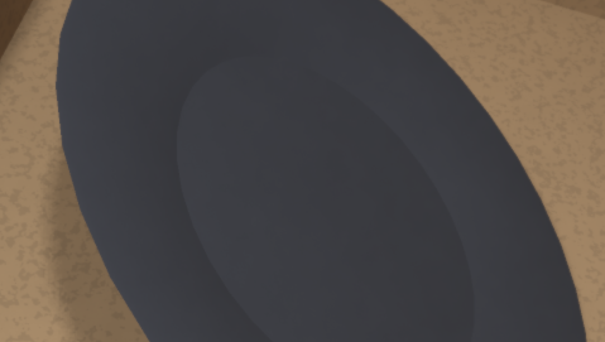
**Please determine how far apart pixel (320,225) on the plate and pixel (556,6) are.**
24.8 cm

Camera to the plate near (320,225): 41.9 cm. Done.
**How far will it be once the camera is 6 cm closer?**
35.9 cm

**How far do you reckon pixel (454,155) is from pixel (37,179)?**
16 cm

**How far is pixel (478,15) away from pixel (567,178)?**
10.3 cm

